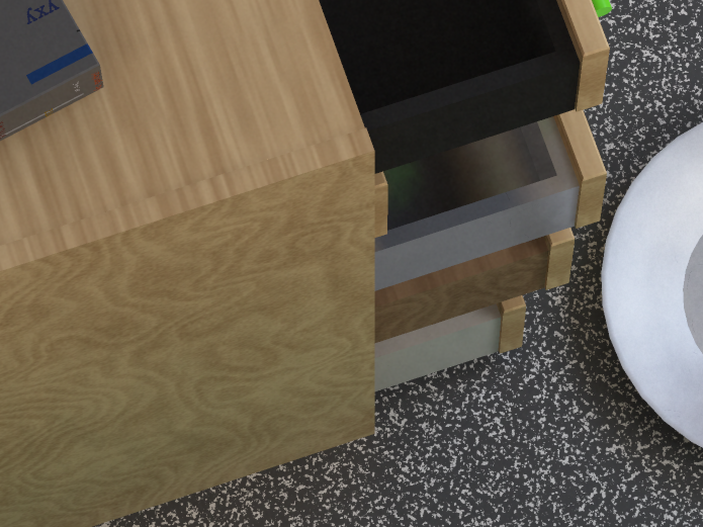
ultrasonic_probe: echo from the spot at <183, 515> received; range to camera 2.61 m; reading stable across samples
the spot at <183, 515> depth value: 2.61 m
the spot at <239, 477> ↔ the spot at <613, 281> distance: 0.25 m
